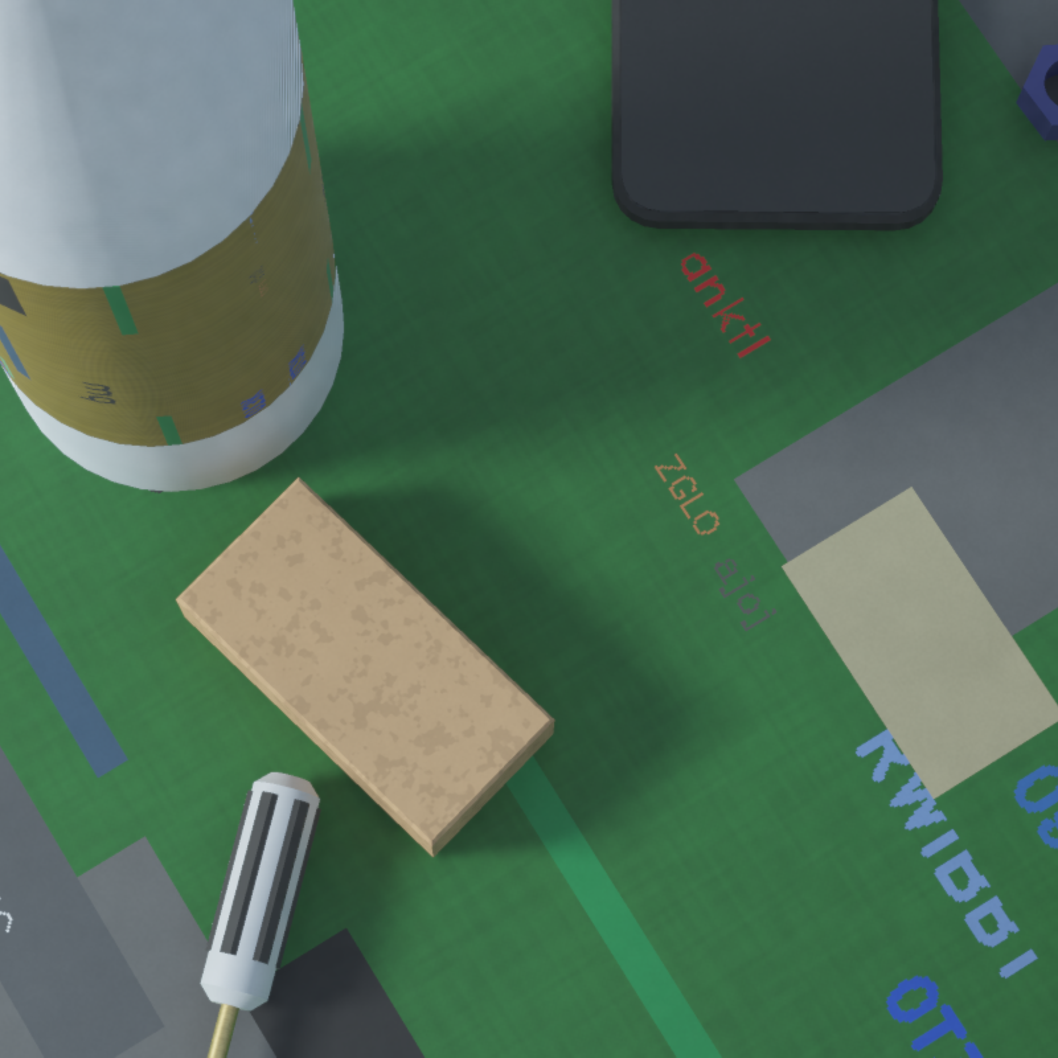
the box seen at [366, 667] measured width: 1.5 inches
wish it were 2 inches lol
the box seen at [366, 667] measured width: 1.5 inches
